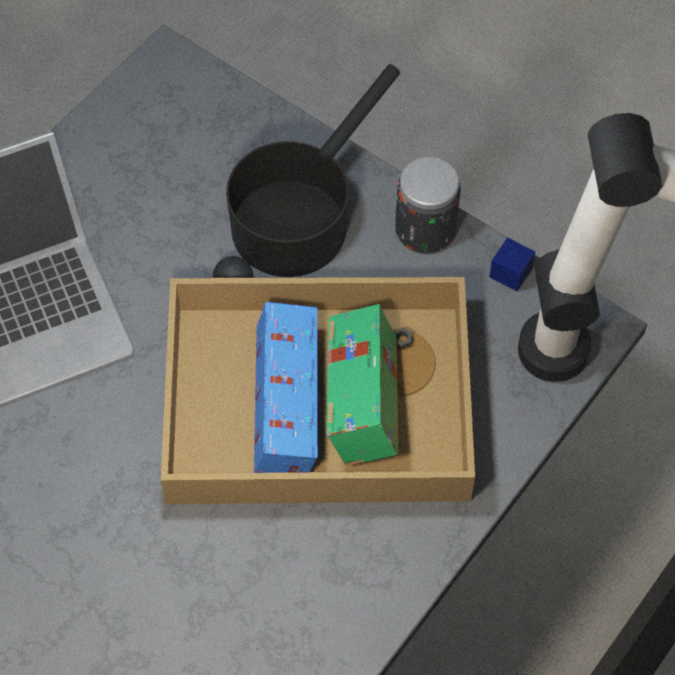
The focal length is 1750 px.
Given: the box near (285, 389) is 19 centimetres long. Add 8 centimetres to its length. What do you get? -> It works out to 27 centimetres.
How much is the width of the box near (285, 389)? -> In reality, the box near (285, 389) is 7 centimetres wide.
